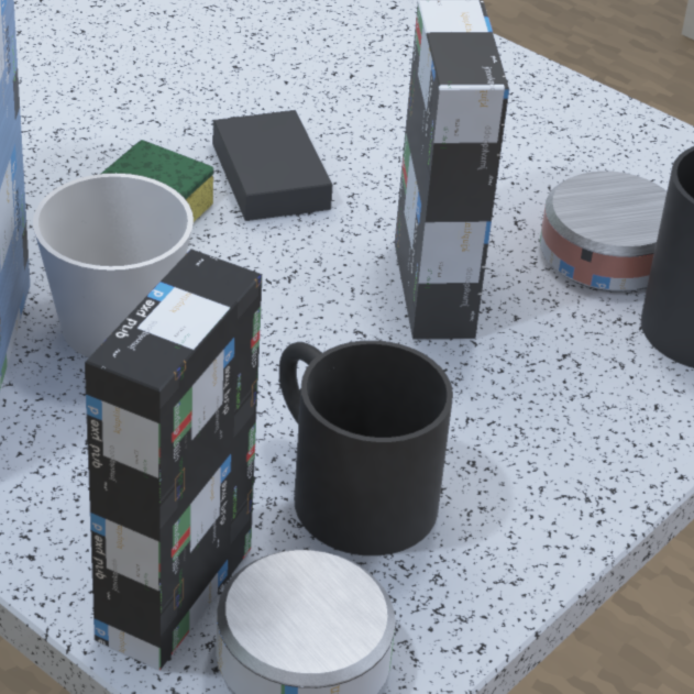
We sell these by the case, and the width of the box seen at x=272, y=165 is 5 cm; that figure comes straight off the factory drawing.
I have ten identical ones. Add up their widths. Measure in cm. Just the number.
50
